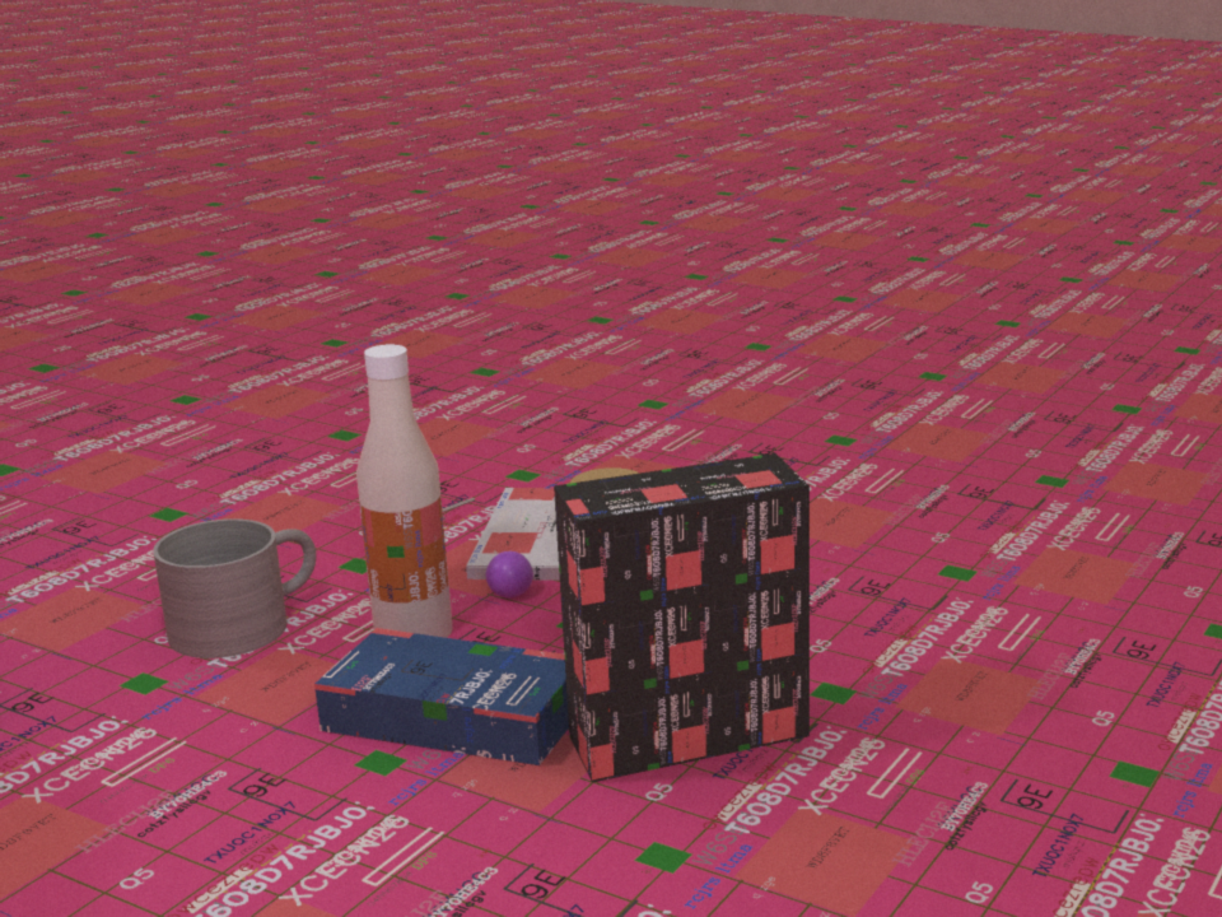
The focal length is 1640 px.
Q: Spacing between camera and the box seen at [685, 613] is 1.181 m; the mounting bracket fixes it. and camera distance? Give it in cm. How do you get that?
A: Depth = 118.1 cm (given)
There's nothing to calculate: the depth is 118.1 cm.
